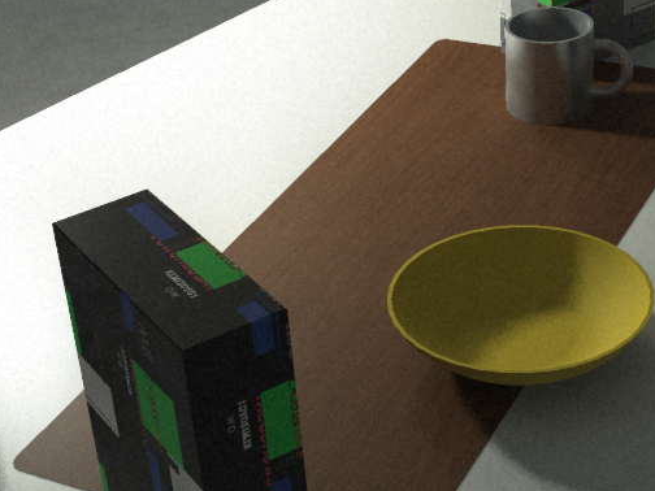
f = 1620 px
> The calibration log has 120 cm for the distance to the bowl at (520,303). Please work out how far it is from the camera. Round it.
120 cm
